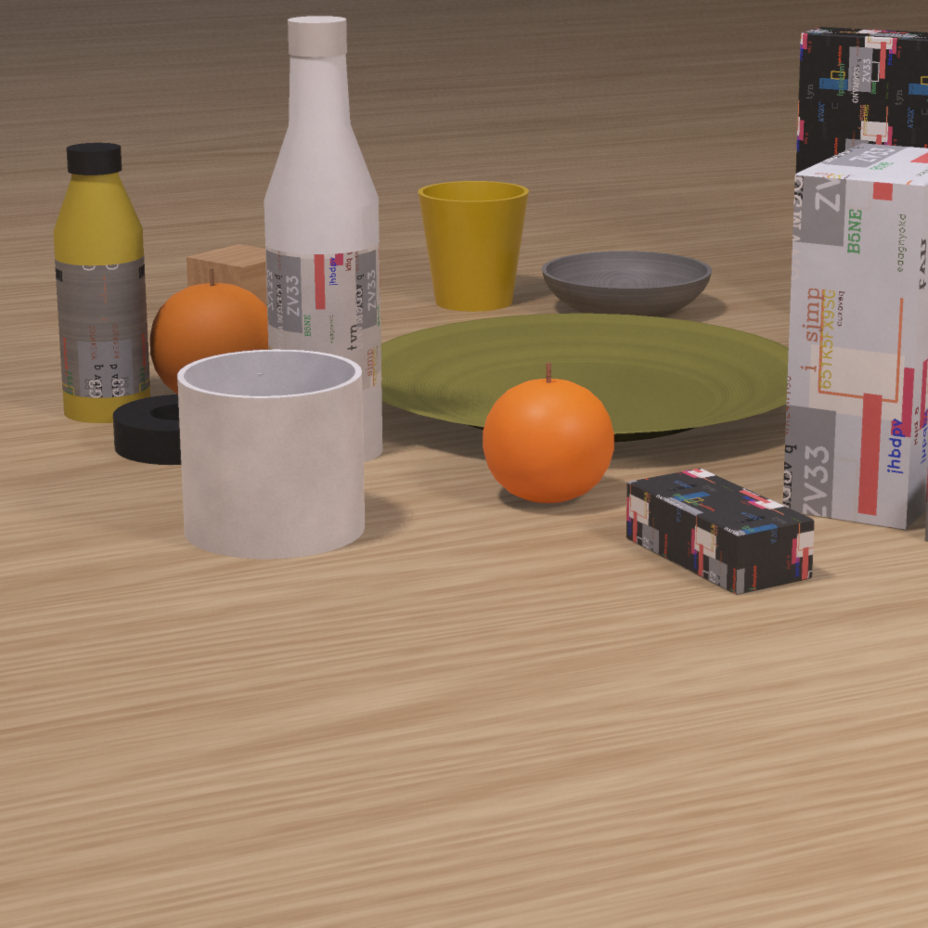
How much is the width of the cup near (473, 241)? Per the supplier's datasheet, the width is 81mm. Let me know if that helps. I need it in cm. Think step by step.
Real span: about 8.1 cm (as stated)
So the width is 8.1 cm.
